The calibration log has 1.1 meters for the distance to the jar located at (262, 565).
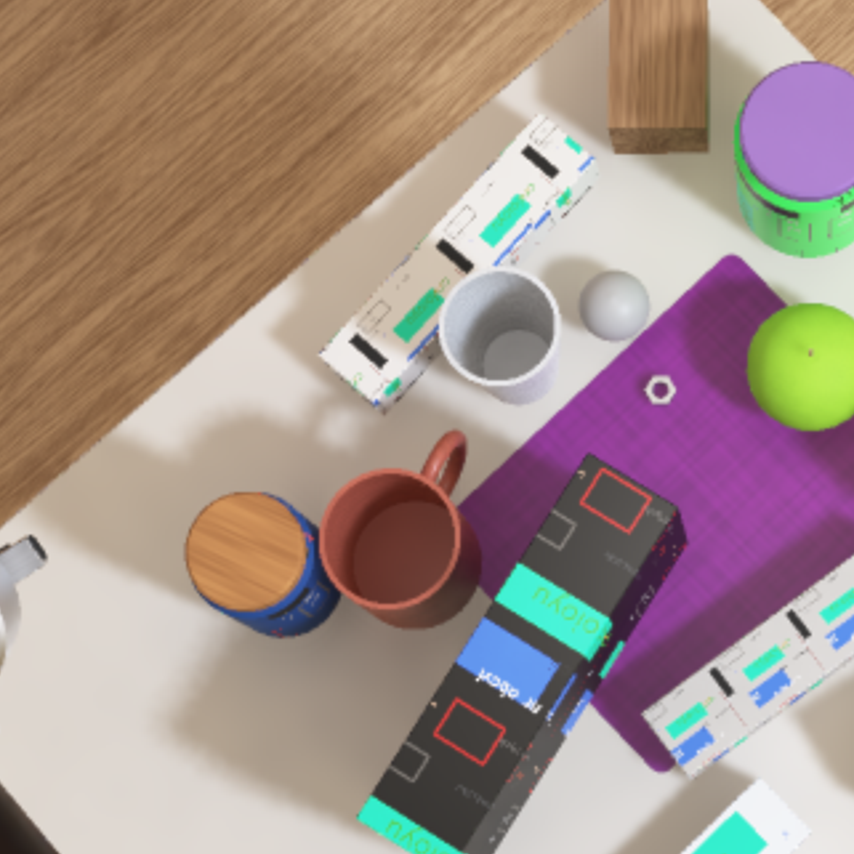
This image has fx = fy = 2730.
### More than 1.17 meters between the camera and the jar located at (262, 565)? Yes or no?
No

